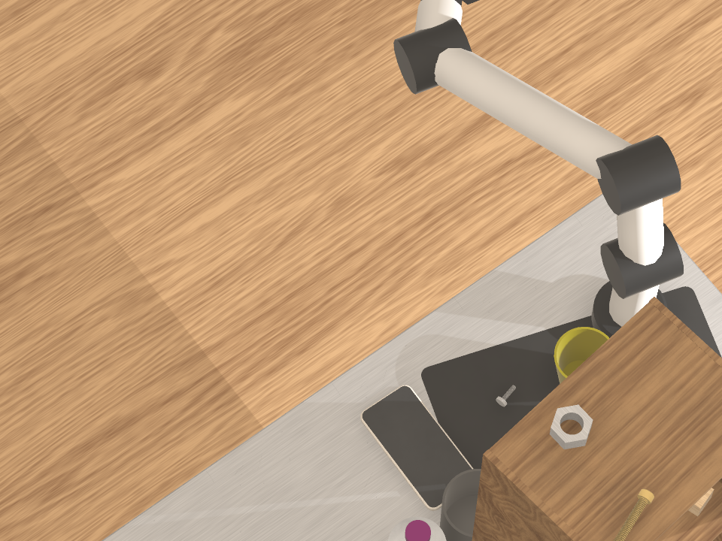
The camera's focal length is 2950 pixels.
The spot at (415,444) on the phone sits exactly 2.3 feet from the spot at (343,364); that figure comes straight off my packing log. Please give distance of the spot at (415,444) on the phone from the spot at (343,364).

2.3 feet

